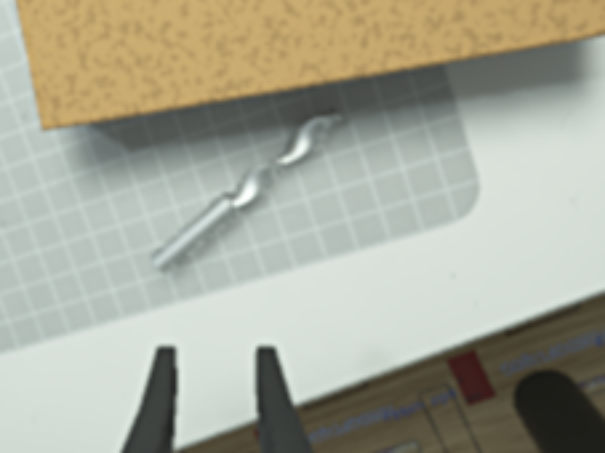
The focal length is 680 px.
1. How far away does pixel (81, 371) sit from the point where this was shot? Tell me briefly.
The depth is 216 mm.
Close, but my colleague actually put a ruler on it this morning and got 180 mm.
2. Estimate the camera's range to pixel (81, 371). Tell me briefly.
You said it's 180 mm.
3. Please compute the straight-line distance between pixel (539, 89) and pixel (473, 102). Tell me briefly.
14 mm
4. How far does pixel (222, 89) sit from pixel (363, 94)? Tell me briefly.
I get 40 mm.
